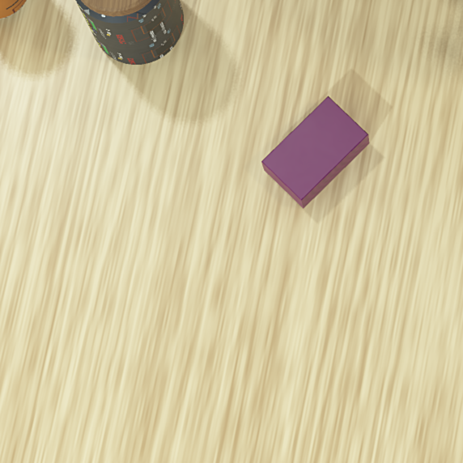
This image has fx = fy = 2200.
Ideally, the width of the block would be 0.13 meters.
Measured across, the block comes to 0.04 meters.
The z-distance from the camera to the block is 1.55 meters.
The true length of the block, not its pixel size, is 0.07 meters.
